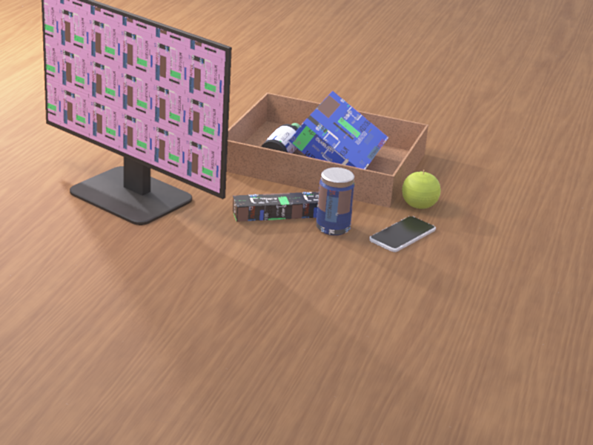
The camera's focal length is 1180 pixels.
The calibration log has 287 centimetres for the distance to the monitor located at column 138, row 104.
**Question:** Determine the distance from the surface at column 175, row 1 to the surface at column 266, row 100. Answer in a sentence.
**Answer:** A straight line from the surface at column 175, row 1 to the surface at column 266, row 100 would be 114 centimetres long.

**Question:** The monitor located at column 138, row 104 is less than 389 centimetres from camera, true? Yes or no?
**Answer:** yes

